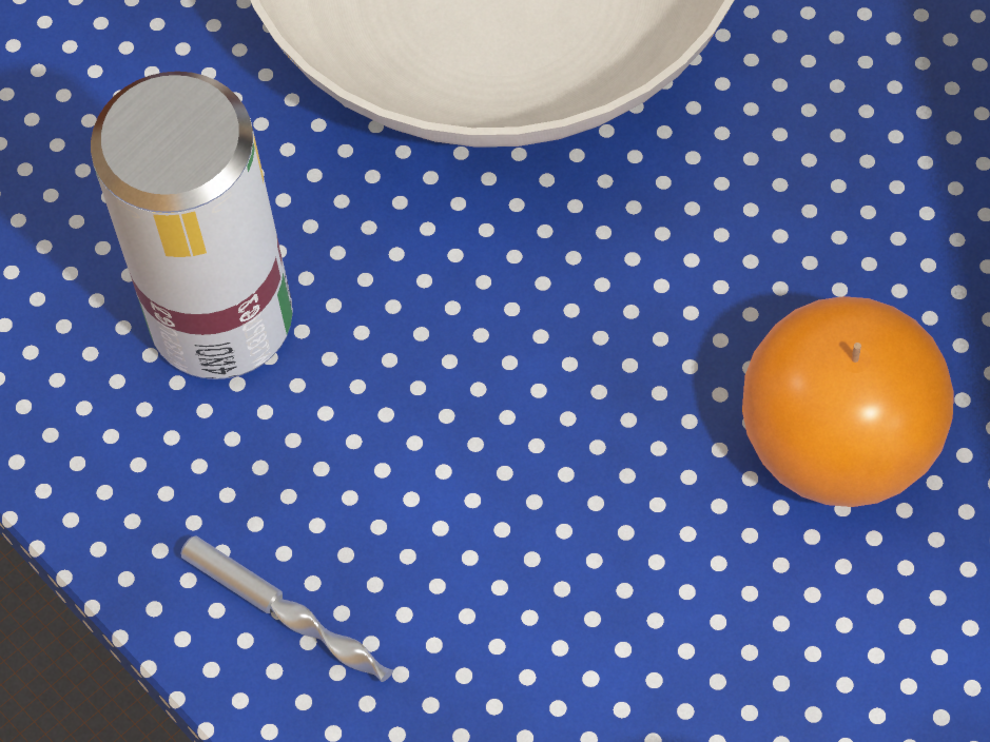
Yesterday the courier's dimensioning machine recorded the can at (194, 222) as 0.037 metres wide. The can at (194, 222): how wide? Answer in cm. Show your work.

Physical span = 3.7 cm (as stated)
There's nothing to calculate: the width is 3.7 cm.
